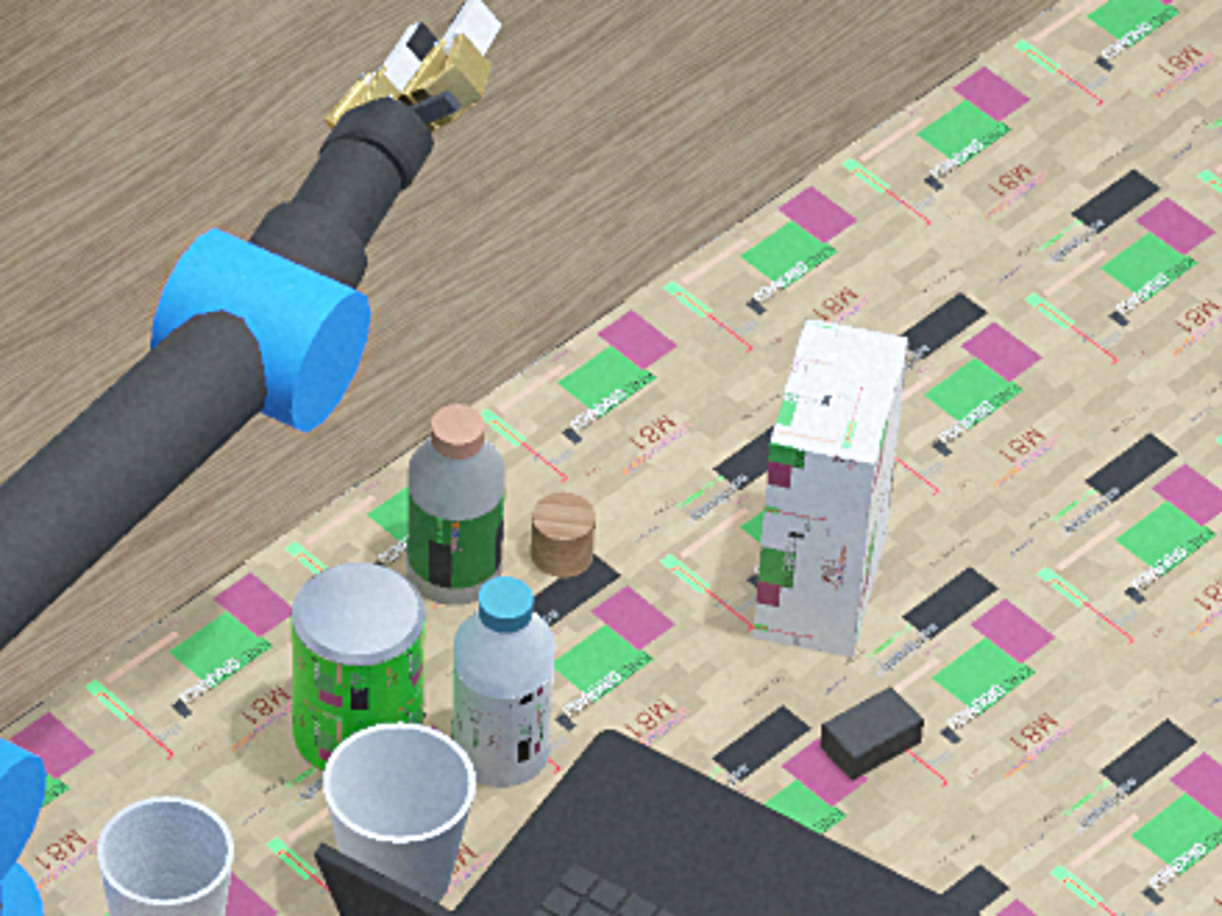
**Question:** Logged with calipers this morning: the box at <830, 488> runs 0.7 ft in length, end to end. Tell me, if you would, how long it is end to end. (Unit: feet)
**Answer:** 0.7 ft

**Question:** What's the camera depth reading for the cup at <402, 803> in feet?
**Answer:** 11.8 ft

